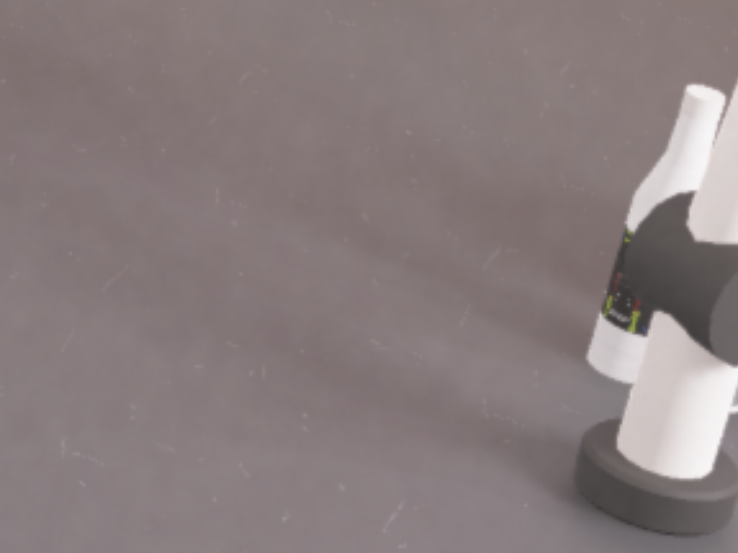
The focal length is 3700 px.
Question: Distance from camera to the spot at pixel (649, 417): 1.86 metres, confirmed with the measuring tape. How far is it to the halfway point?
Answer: 0.93 metres

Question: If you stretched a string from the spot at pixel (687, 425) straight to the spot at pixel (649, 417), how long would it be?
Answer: Around 0.02 metres

